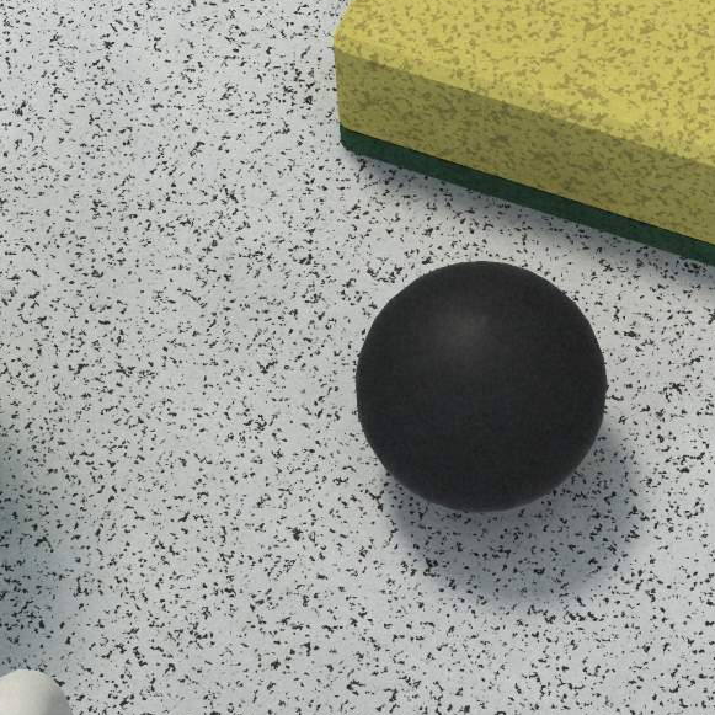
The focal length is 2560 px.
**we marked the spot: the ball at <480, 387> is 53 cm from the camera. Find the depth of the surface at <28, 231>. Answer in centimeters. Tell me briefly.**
It's 61.7 cm away.

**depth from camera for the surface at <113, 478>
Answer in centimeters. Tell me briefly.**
It's 58.1 cm away.

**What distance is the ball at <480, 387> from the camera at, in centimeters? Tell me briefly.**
53 cm, going by the figure you gave.

